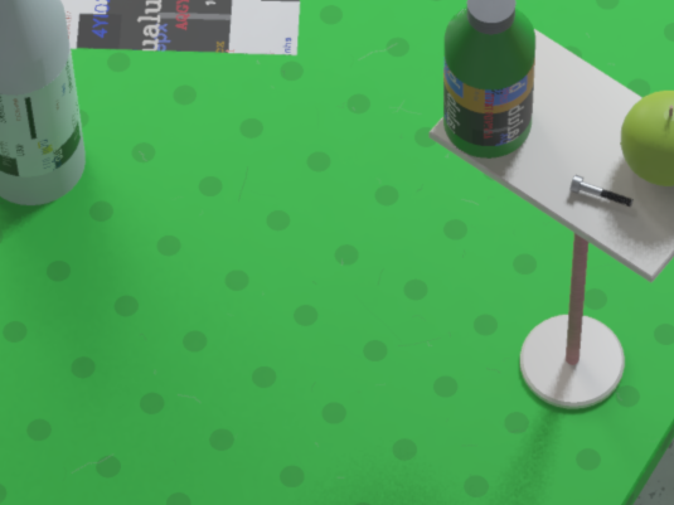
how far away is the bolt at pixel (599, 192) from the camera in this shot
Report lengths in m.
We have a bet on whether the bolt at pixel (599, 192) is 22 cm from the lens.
2.46m.

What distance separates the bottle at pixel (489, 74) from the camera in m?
2.4m.

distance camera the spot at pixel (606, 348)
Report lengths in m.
2.73m.

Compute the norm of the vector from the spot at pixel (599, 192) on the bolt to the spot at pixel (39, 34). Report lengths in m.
0.43m.

